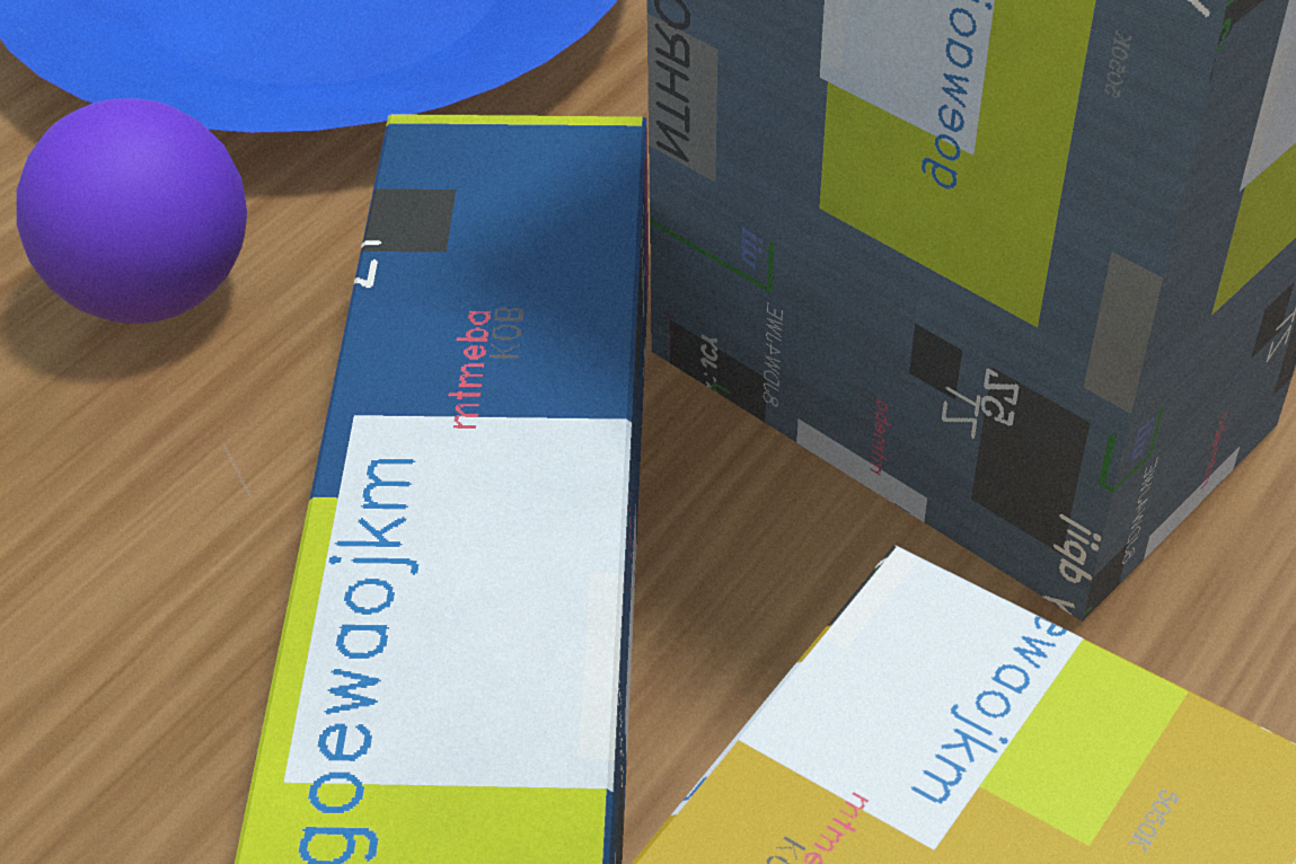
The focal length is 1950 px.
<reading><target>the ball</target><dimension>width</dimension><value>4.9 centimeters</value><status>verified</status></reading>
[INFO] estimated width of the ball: 4.9 centimeters
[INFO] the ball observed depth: 41.9 centimeters
